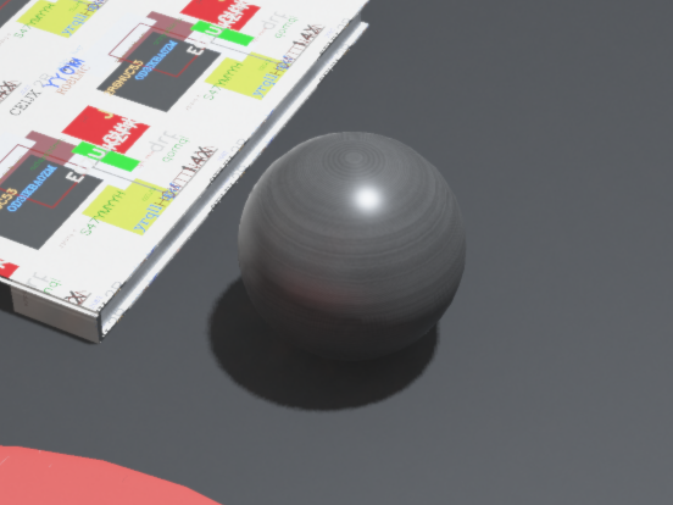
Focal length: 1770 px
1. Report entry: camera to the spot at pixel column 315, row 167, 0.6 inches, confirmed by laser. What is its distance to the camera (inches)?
0.6 inches can't be right. It looks like about 16.5 inches.
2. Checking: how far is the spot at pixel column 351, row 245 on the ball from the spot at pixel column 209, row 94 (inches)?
4.7 inches.
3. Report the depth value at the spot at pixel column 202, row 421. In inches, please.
17.1 inches.
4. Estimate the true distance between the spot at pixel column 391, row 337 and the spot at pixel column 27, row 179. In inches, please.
4.8 inches.
